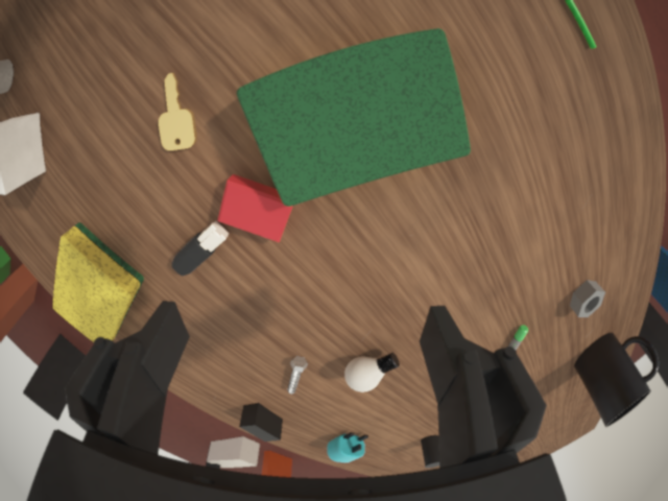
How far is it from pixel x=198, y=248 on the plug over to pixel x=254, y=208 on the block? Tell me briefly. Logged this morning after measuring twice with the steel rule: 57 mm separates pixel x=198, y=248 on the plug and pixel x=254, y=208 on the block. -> The distance from pixel x=198, y=248 on the plug to pixel x=254, y=208 on the block is 57 mm.
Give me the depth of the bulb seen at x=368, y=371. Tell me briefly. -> In camera coordinates, the bulb seen at x=368, y=371 has a depth of 260 mm.
